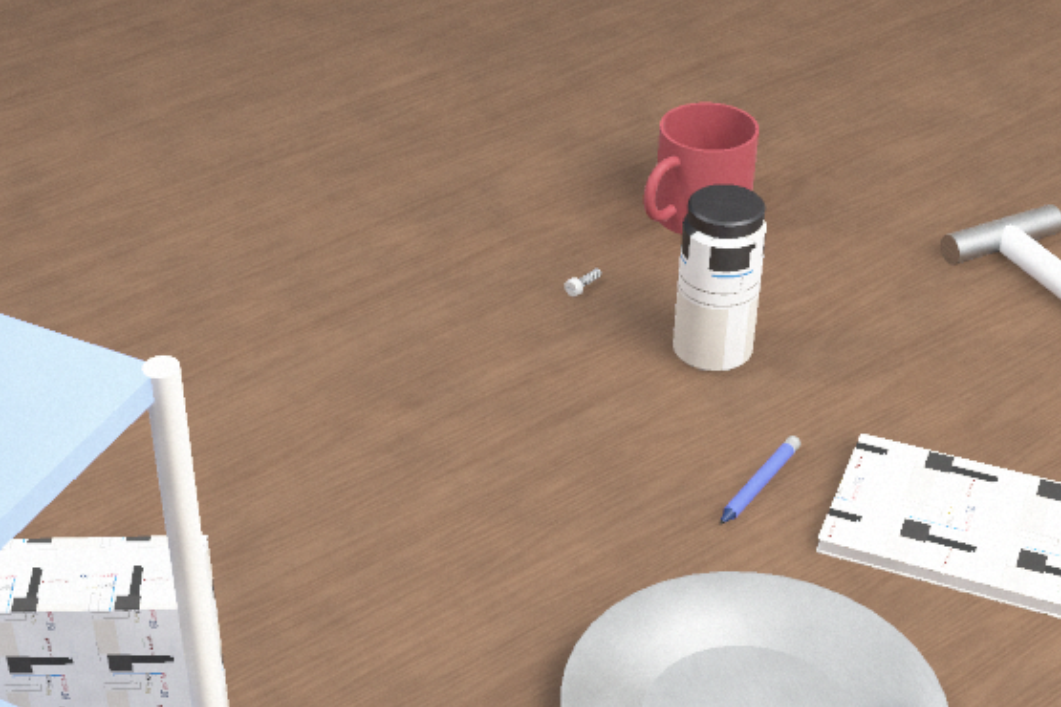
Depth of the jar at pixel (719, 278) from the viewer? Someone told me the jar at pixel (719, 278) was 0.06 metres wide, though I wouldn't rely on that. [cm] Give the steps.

Physical size ≈ 6.1 cm
Opposite edges: (680, 273), (759, 281)
Size in the image = sqrt((759 - 680)^2 + (281 - 273)^2) = 79 px
Focal length ≈ 1830 px
Distance from the camera = focal length * physical size / size in the image = 1830 * 6.1 / 79 = 141.3 cm
